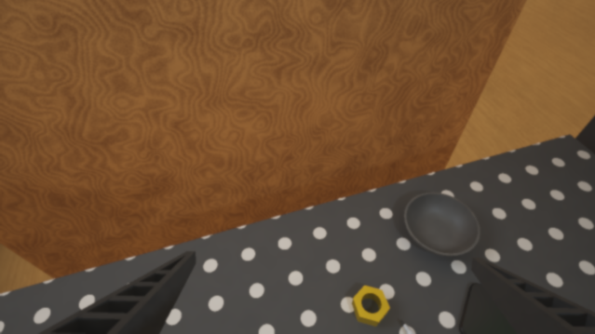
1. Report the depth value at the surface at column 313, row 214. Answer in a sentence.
The z-distance from the camera to the surface at column 313, row 214 is 51 centimetres.
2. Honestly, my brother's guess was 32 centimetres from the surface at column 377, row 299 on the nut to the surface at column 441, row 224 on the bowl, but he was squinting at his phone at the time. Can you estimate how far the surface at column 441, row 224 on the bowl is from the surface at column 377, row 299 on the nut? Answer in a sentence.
Measured in 3D, the distance from the surface at column 377, row 299 on the nut to the surface at column 441, row 224 on the bowl is 15.6 centimetres.
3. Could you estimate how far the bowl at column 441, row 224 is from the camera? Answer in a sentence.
The depth at the bowl at column 441, row 224 is 48.8 centimetres.
